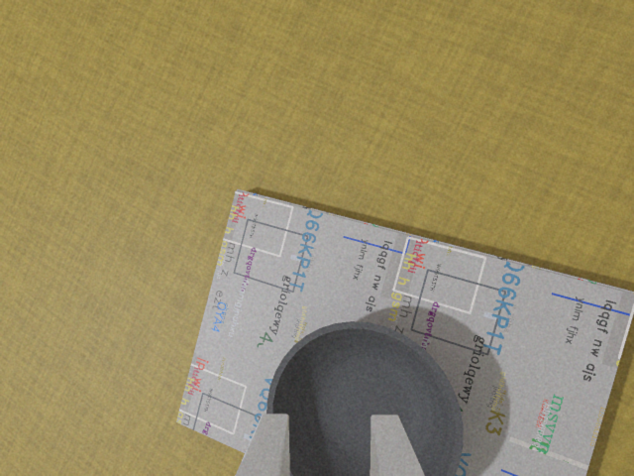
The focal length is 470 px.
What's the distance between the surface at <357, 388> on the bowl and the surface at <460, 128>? 13.3 cm.
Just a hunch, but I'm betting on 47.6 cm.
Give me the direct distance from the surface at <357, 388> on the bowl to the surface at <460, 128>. 13.3 cm.
